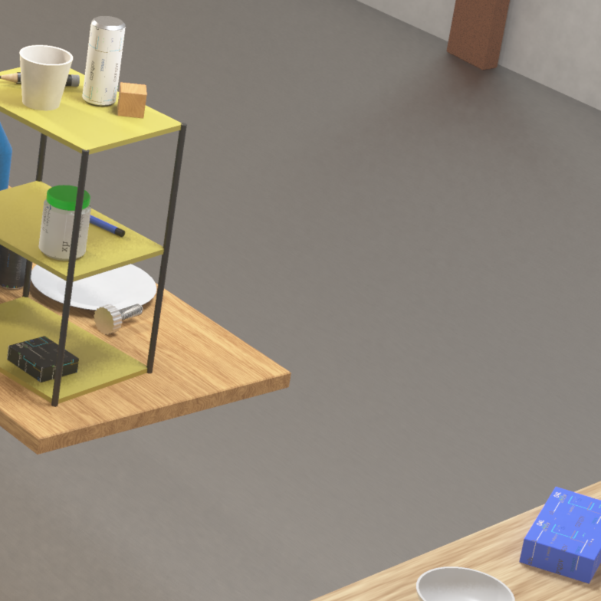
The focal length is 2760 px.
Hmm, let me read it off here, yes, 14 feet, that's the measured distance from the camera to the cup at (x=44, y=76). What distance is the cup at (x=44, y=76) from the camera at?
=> 14 feet
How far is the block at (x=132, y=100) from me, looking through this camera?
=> 14.1 feet
